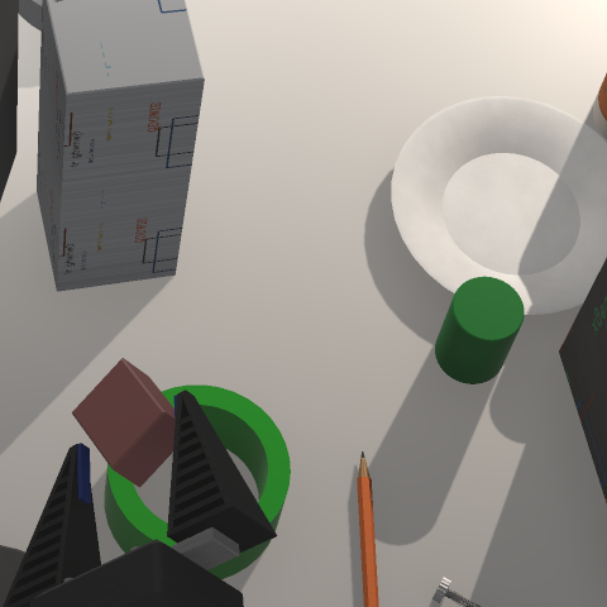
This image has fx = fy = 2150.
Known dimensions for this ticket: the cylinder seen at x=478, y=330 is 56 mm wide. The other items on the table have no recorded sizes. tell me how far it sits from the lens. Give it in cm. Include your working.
Physical size = 5.6 cm (your figure)
Edge pixels: (447, 316), (512, 345)
Apparent size = sqrt((512 - 447)^2 + (345 - 316)^2) = 71 px
Depth = focal length * physical size / apparent size = 2150 * 5.6 / 71 = 169.6 cm
